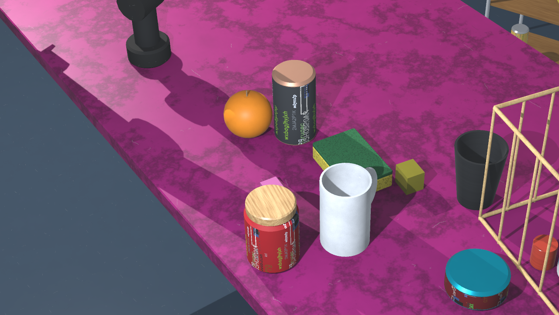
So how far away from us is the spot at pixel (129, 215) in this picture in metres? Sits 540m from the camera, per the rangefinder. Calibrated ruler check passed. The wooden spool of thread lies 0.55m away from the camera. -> That 540m doesn't fit this picture. I'd estimate 2.82m.
